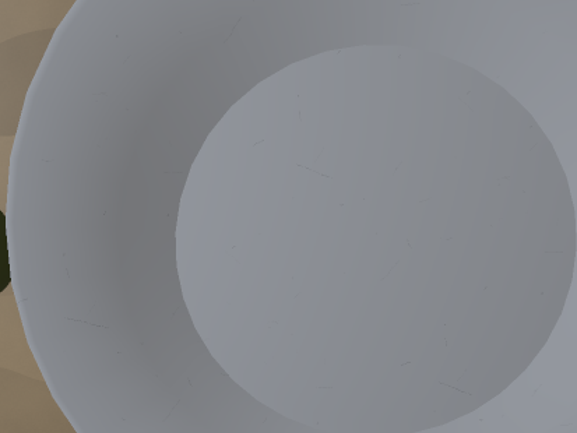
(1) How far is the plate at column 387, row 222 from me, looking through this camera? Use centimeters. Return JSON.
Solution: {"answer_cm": 20.4}
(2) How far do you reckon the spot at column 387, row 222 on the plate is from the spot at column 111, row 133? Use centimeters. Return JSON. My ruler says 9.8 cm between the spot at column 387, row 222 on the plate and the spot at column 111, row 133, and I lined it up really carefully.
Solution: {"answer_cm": 9.8}
